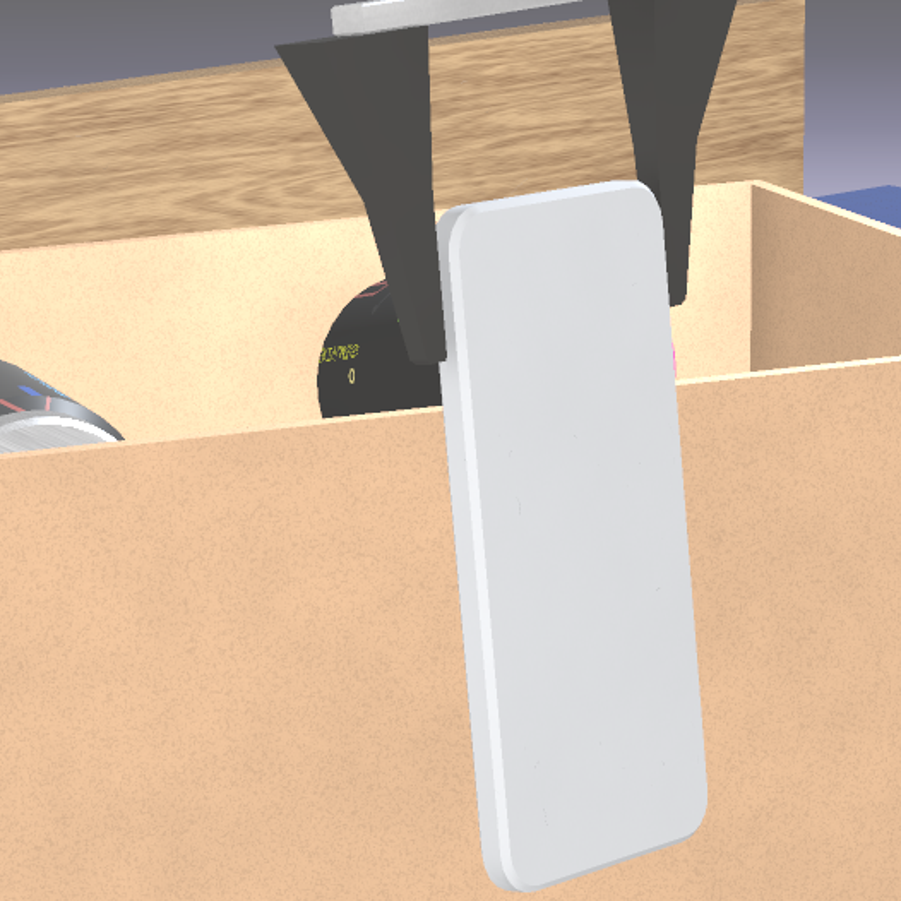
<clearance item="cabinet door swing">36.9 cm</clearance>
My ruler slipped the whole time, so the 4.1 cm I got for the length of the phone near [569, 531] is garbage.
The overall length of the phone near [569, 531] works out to 14.3 cm.
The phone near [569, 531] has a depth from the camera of 92.3 cm.
